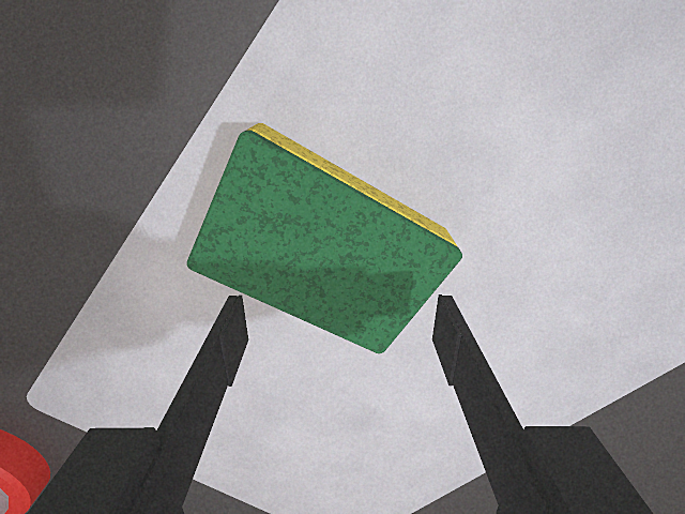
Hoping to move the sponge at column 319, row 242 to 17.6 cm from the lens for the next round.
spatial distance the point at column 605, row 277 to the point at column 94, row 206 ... 25.7 cm
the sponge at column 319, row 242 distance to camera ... 14.2 cm
